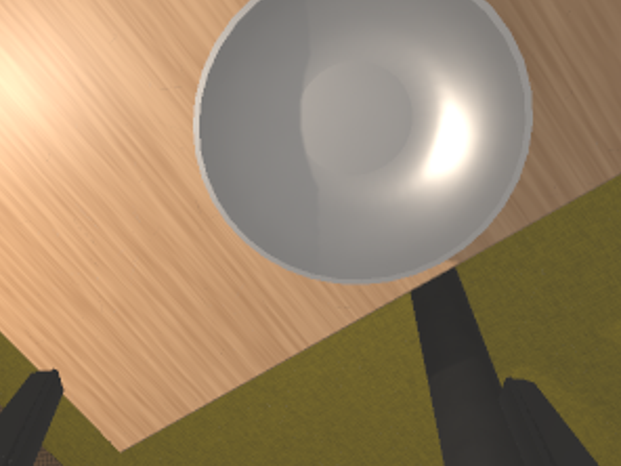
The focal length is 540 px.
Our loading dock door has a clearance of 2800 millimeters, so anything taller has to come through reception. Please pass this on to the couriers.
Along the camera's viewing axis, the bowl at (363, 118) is 294 millimeters out.
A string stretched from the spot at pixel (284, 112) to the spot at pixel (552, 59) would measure 136 millimeters.
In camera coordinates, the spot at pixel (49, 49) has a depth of 292 millimeters.
